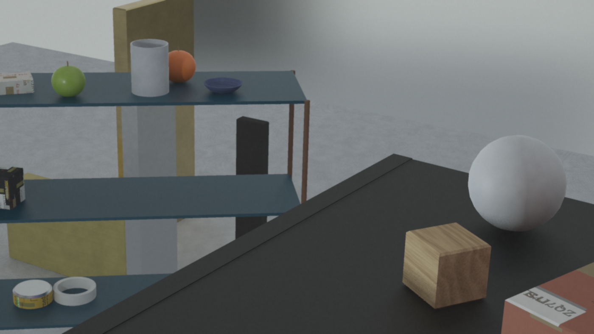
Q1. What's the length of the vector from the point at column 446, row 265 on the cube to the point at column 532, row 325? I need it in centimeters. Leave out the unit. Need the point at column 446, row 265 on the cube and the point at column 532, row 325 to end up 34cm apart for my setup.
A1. 11

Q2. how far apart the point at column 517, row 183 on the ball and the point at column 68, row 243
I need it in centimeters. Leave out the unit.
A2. 301

